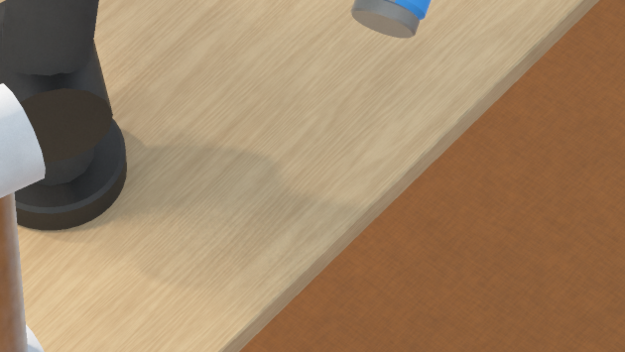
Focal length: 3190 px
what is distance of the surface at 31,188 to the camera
around 2.91 meters
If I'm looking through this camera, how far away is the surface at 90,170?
around 2.92 meters
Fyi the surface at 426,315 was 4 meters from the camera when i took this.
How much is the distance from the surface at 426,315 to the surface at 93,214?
around 1.12 meters
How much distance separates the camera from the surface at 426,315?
4 meters
